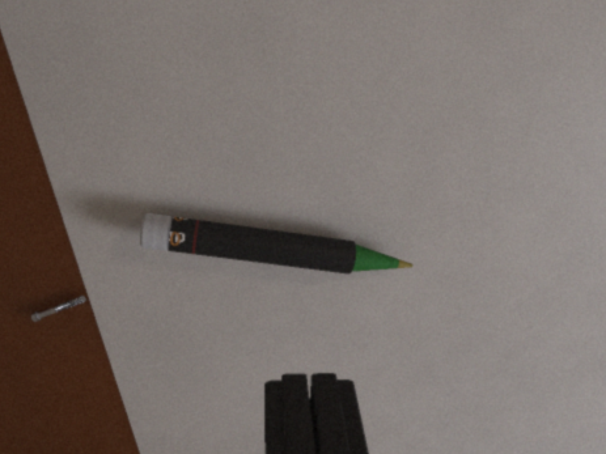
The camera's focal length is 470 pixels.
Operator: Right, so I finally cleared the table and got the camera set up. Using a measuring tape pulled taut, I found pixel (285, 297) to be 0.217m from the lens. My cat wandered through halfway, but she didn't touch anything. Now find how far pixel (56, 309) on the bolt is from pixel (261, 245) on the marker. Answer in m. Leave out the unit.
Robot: 0.101
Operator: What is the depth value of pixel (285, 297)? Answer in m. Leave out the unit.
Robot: 0.217
